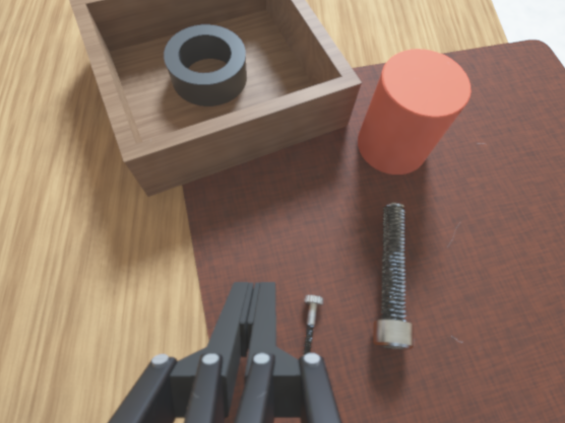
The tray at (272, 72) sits 0.24 m from the camera.
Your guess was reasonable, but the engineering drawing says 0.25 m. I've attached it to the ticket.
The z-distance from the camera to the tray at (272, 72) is 0.25 m.
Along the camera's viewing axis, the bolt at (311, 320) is 0.18 m out.
